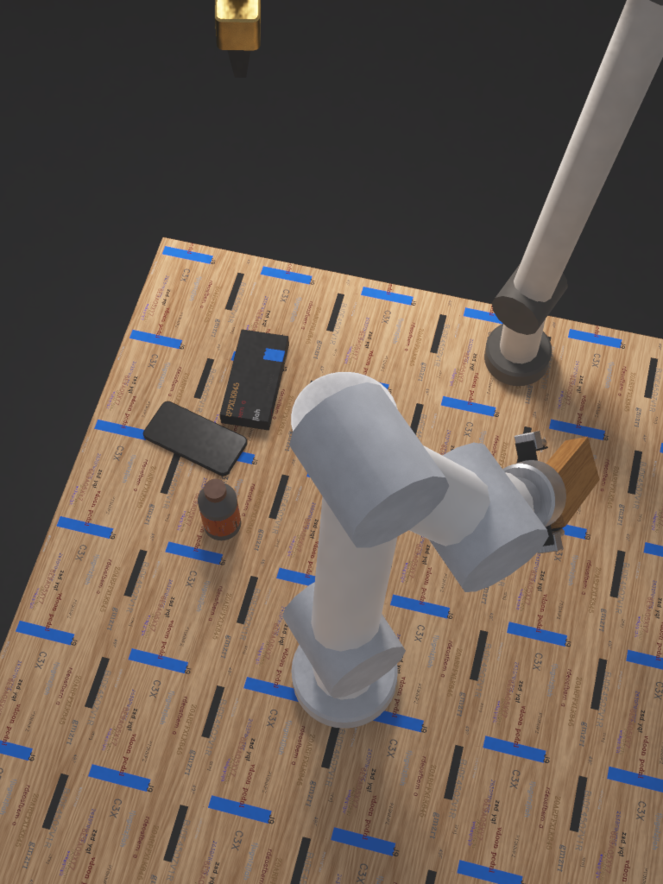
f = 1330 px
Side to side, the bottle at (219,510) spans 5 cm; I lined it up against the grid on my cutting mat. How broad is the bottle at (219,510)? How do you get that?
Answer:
True span = 5.0 cm (as stated)
So the width is 5.0 cm.
